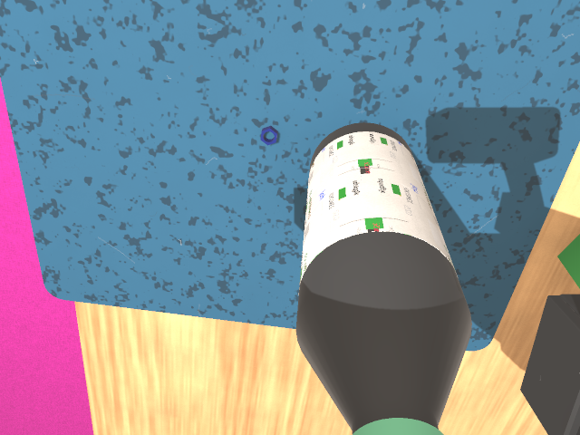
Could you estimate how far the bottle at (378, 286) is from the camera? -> approx. 16.2 cm
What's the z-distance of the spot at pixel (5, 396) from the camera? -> approx. 172 cm
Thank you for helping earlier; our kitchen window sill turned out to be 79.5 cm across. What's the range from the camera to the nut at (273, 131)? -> approx. 28.9 cm
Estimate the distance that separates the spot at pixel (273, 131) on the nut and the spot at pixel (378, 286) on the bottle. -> approx. 15.3 cm
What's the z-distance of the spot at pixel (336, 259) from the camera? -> approx. 17.8 cm
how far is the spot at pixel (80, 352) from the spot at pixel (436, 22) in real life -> approx. 161.9 cm
